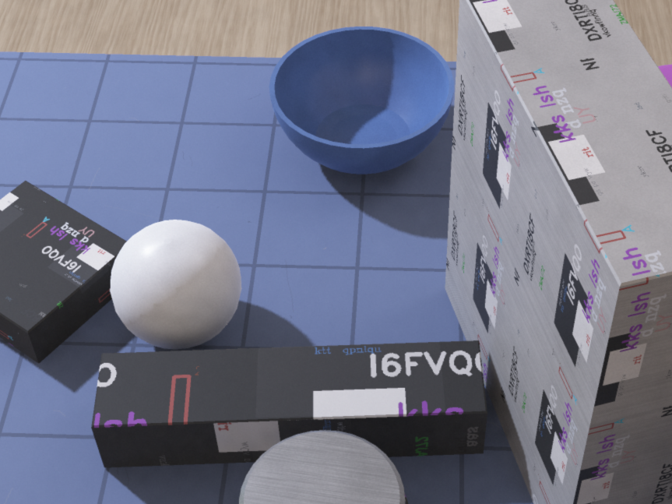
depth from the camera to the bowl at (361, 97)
Approx. 772 millimetres
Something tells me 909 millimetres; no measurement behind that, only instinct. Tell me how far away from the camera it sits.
Approx. 772 millimetres
